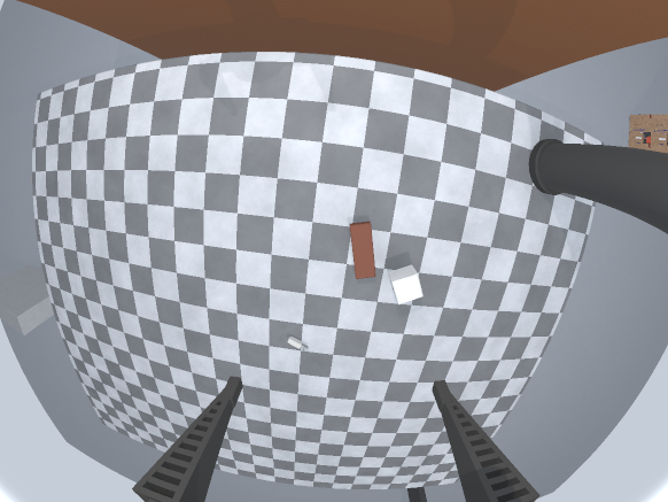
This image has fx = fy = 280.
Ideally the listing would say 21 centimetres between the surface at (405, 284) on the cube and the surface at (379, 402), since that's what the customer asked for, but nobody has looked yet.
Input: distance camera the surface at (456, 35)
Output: 47.2 centimetres
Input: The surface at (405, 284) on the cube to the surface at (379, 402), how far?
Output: 27.6 centimetres
